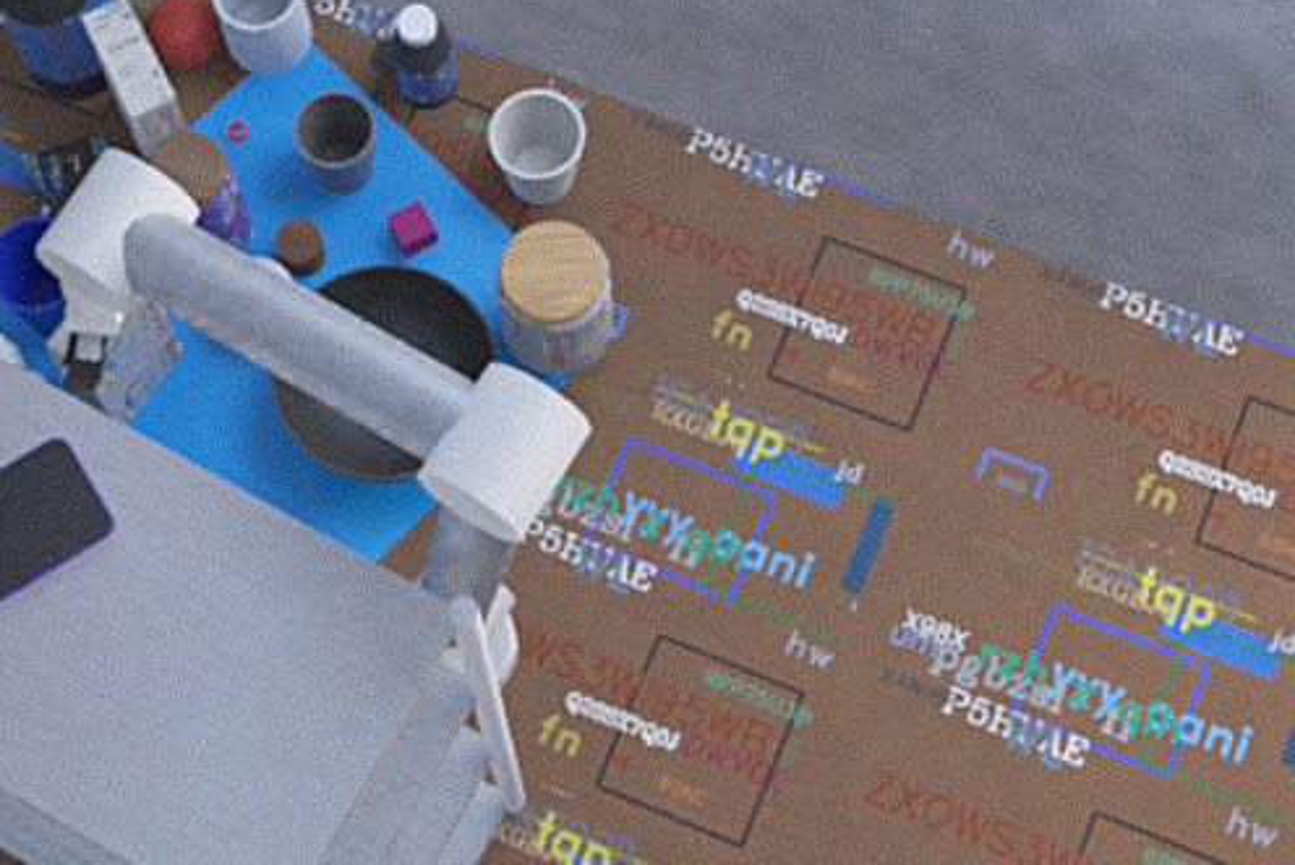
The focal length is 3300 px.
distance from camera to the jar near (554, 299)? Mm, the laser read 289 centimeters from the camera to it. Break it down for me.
Distance from the camera = 289.0 cm (as stated)
Answer: 289.0 cm
